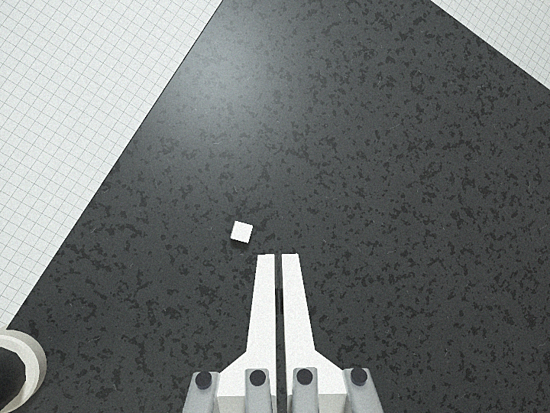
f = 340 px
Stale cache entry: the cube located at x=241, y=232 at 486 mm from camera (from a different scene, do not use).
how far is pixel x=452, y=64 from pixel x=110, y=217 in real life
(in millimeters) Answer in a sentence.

The Euclidean distance from pixel x=110, y=217 to pixel x=452, y=64 measures 531 mm.

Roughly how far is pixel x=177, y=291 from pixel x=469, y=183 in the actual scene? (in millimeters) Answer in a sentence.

The straight-line distance between pixel x=177, y=291 and pixel x=469, y=183 is 446 mm.

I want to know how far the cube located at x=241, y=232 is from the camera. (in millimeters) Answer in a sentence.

The range from the camera to the cube located at x=241, y=232 is 423 mm.

